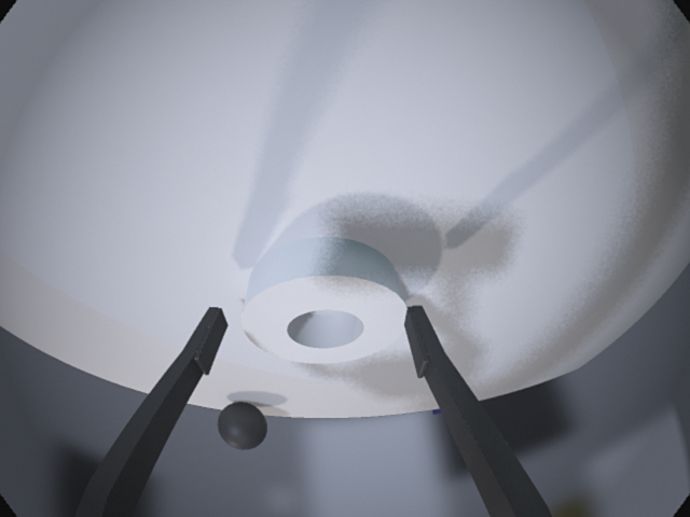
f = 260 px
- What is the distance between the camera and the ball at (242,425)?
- roughly 20.9 centimeters
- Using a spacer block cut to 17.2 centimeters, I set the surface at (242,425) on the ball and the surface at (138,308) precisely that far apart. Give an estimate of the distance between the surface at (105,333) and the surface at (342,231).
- roughly 21.4 centimeters
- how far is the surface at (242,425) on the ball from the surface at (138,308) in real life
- 17.2 centimeters
